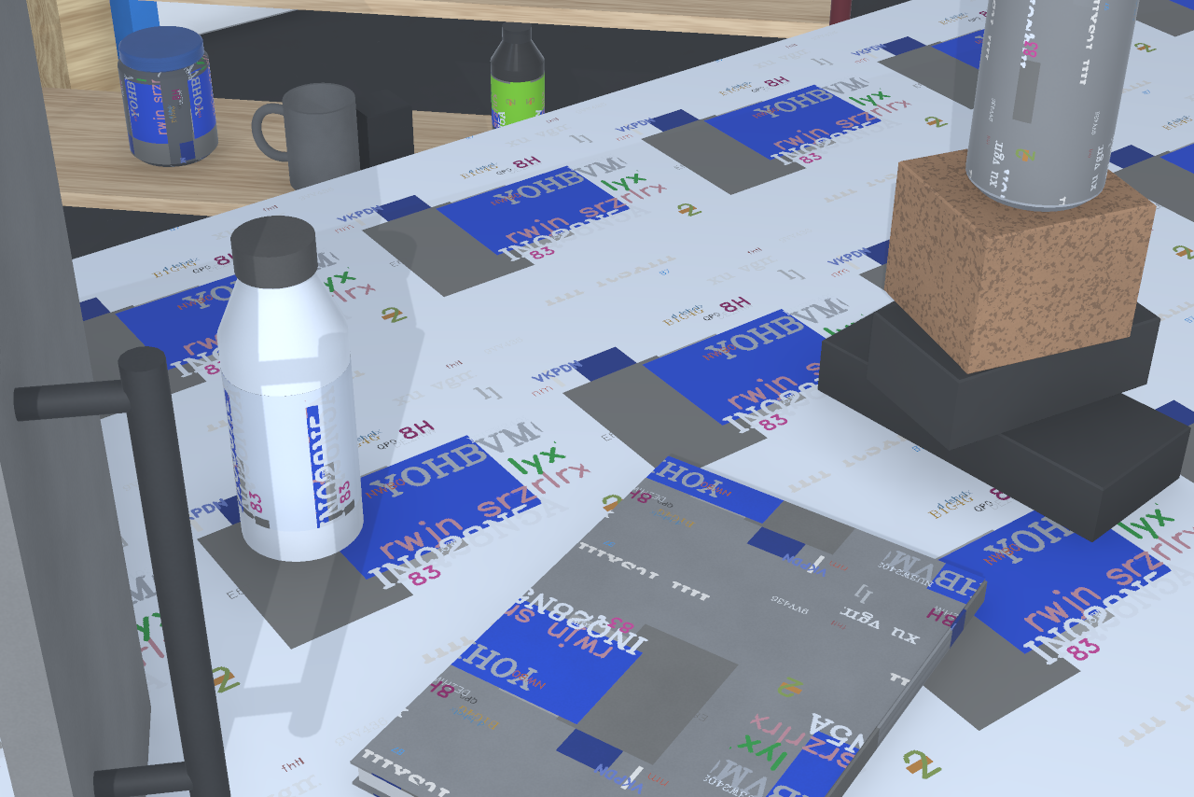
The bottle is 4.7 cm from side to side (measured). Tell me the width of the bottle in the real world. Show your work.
Real span ~ 4.7 cm (as stated)
Answer: 4.7 cm
